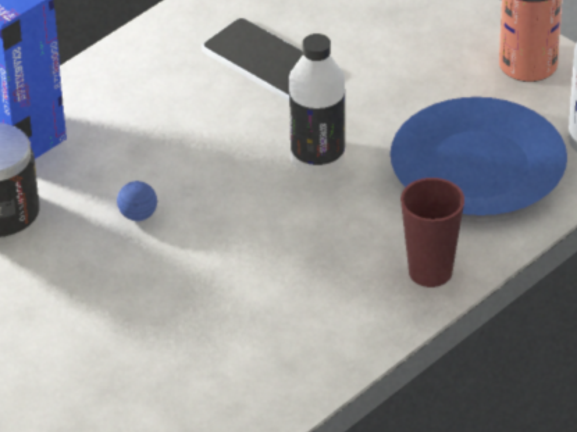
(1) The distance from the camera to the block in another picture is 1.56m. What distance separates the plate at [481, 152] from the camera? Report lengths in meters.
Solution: 3.08m.
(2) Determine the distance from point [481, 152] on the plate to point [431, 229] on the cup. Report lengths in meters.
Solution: 0.24m.
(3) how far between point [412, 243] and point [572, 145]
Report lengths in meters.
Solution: 0.28m.
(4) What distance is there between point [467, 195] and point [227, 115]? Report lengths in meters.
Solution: 0.29m.
